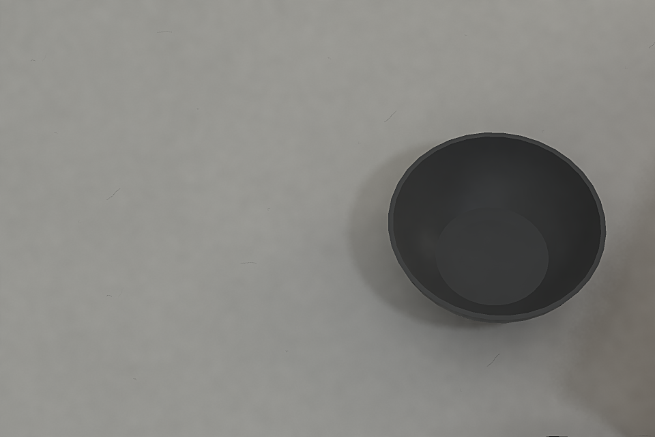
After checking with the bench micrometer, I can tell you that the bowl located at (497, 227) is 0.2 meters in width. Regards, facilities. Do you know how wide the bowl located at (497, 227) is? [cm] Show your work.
Actual size = 20.0 cm (your figure)
So the width is 20.0 cm.
